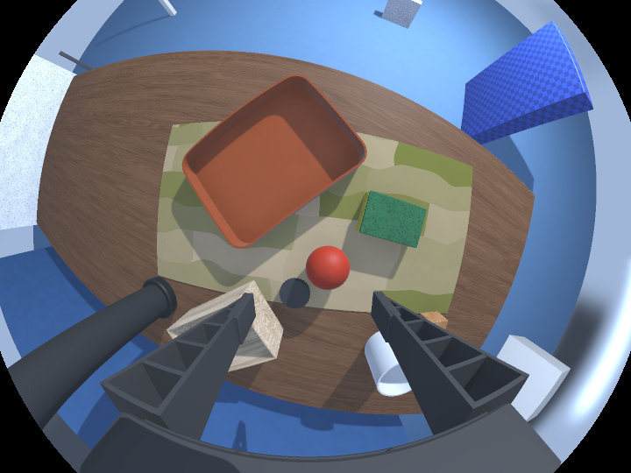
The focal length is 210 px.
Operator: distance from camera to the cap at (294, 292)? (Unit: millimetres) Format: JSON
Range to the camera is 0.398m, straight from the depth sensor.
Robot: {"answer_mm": 398}
